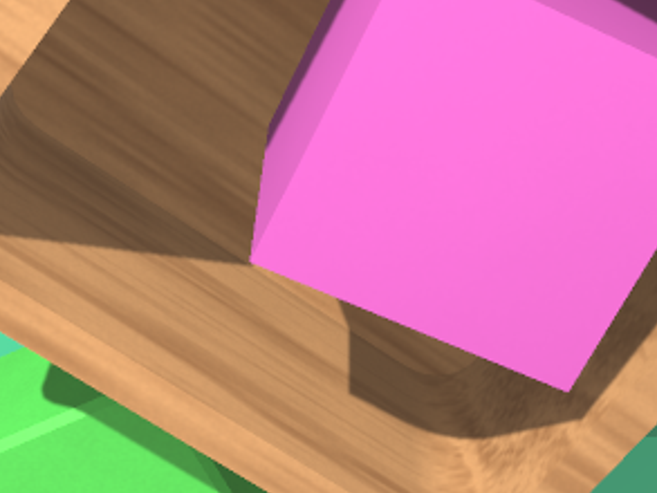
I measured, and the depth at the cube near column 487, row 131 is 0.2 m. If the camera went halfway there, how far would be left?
0.1 m
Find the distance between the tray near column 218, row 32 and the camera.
approximately 0.25 m
